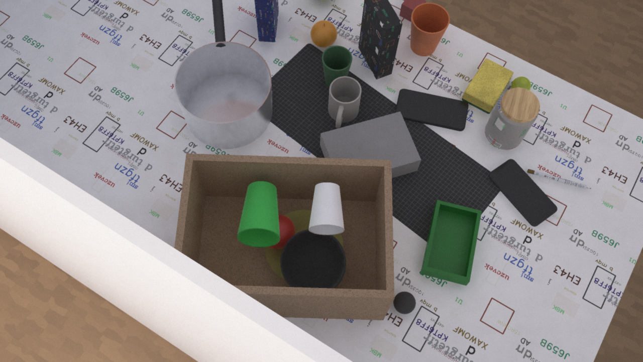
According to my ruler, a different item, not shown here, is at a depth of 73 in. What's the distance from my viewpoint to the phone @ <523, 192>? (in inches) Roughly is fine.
Roughly 53 in.
